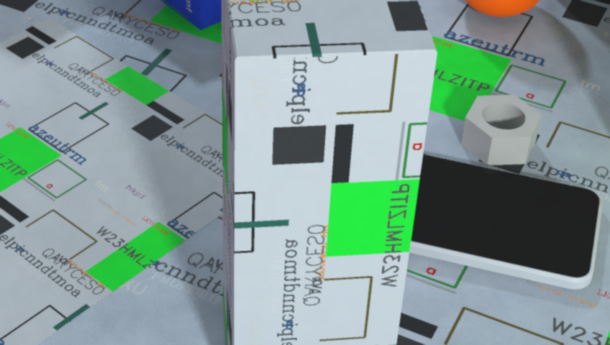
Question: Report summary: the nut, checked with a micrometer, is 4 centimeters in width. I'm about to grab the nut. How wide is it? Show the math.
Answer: True span ≈ 4.0 cm (as stated)
So the width is 4.0 cm.
